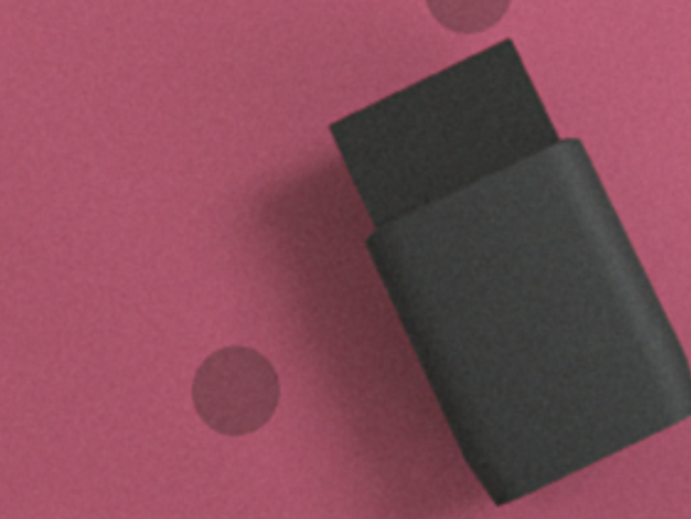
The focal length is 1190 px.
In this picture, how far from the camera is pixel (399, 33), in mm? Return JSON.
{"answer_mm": 150}
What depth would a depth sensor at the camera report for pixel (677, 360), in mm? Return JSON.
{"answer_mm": 126}
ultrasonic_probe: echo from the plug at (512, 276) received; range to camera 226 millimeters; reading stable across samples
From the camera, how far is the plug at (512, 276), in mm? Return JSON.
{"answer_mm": 226}
